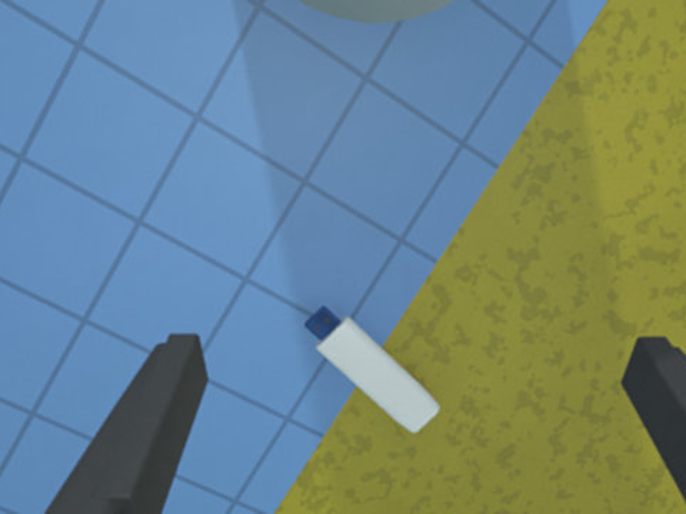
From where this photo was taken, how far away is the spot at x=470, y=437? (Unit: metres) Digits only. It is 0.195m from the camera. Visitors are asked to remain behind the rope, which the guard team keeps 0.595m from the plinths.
0.195
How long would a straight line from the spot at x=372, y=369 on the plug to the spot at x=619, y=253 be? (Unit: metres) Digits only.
0.096
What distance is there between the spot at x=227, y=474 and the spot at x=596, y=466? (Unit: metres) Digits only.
0.14
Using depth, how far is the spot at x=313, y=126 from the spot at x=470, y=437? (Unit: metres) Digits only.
0.125
